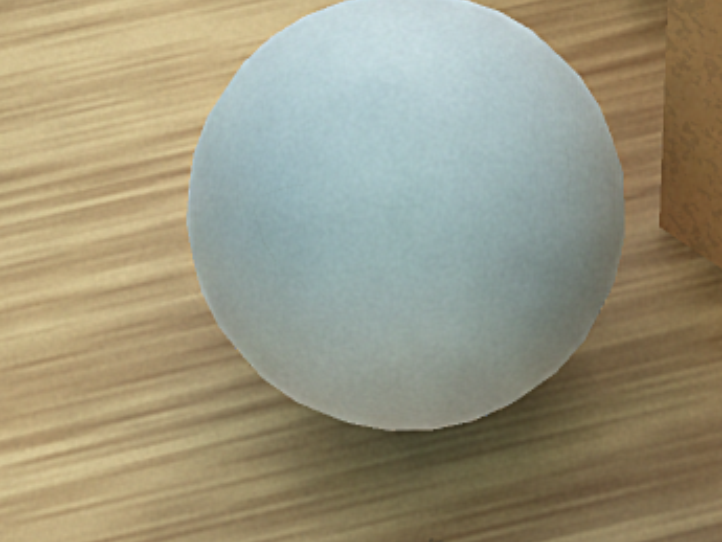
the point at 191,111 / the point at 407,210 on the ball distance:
0.099 m
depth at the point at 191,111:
0.417 m
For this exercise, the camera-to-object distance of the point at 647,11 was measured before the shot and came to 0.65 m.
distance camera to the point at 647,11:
0.65 m
